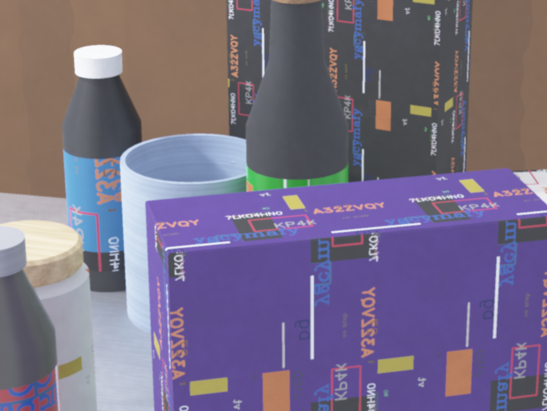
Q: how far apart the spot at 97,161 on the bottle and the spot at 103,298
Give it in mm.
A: About 92 millimetres
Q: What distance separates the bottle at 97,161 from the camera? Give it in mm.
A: About 993 millimetres
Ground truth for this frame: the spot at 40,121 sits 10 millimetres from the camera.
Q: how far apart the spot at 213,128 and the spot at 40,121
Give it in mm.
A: About 167 millimetres
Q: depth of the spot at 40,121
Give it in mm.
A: Roughly 1445 millimetres. The 10 millimetres figure must have the wrong number or unit.
